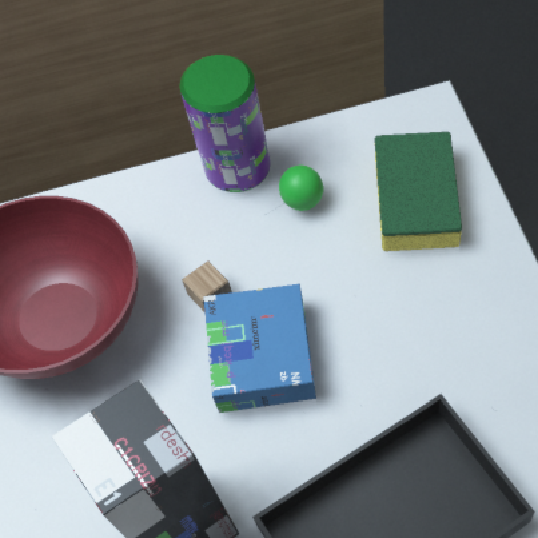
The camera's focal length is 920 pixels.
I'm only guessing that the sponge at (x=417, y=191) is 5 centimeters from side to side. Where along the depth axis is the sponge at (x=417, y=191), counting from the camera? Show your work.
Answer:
Real size ≈ 7.5 cm
Endpoints: (378, 194), (456, 188)
Size in the image = √((456 - 378)² + (194 - 188)²) = 78 px
Distance from the camera = focal length × real size / size in the image = 920 × 7.5 / 78 = 88.5 cm
